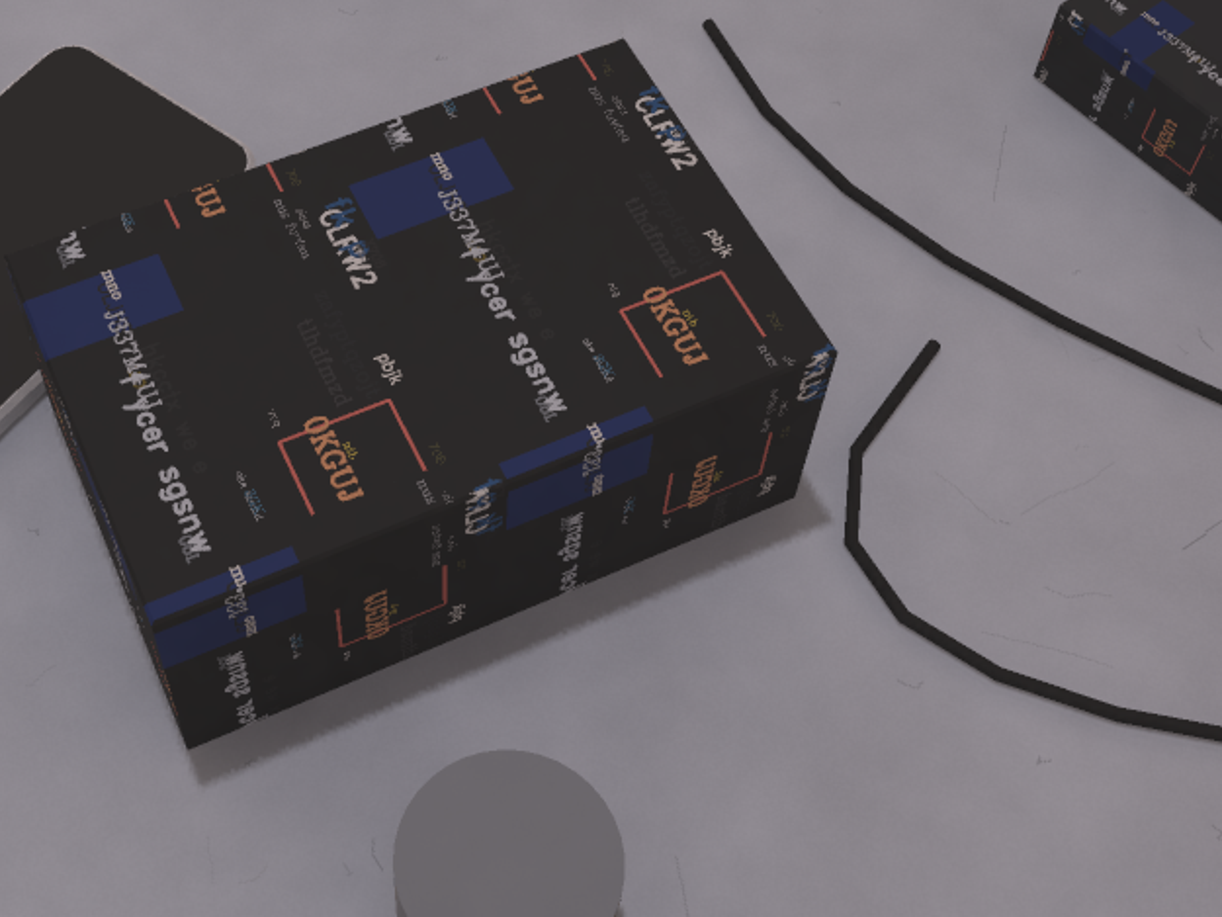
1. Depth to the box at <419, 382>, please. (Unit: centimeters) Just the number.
41.1
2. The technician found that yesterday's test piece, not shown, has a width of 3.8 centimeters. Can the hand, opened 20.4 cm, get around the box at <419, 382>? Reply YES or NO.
YES
